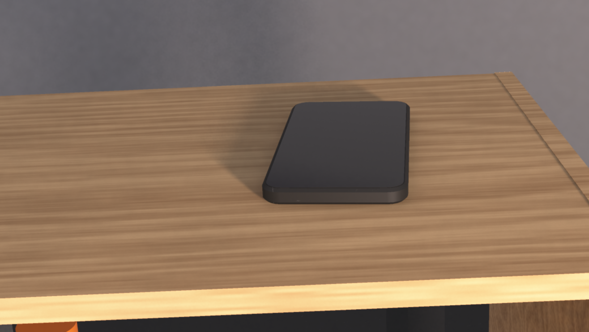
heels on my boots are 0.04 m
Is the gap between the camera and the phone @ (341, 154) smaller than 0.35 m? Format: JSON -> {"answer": false}
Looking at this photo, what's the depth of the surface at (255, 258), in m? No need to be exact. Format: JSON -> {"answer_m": 0.41}
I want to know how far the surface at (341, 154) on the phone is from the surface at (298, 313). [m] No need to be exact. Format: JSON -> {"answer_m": 2.66}
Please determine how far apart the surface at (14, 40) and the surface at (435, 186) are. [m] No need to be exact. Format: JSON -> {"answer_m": 4.05}
